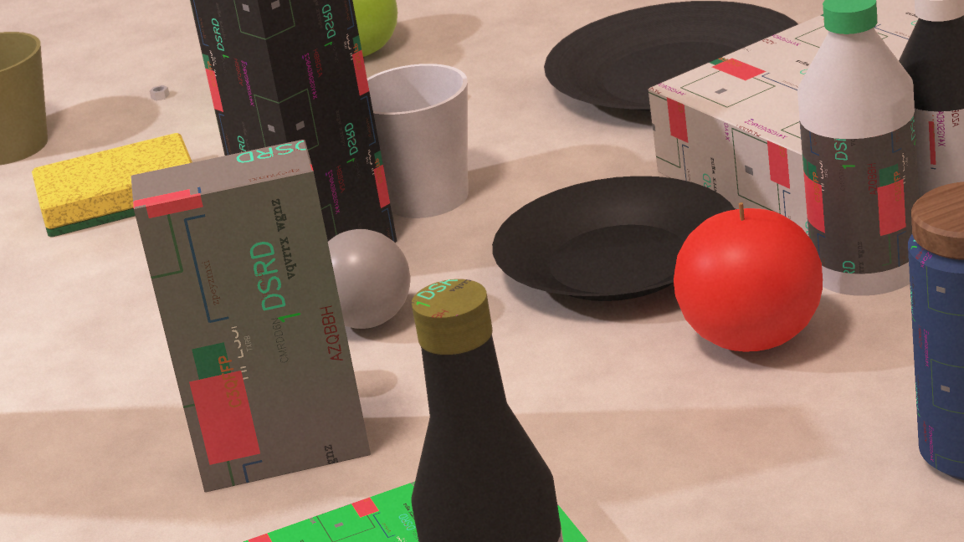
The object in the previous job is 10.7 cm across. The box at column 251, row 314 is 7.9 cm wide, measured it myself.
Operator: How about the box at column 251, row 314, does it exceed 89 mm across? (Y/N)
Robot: N
